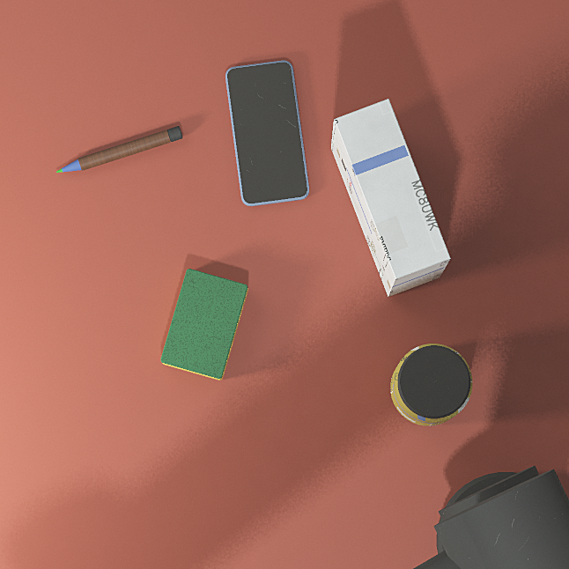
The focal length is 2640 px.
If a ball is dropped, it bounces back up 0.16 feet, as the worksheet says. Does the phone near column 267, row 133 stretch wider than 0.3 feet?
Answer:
no
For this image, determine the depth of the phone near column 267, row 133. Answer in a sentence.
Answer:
The phone near column 267, row 133 has a depth from the camera of 9 feet.
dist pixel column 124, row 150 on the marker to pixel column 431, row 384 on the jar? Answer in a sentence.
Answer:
A string stretched from pixel column 124, row 150 on the marker to pixel column 431, row 384 on the jar would measure 1.3 feet.
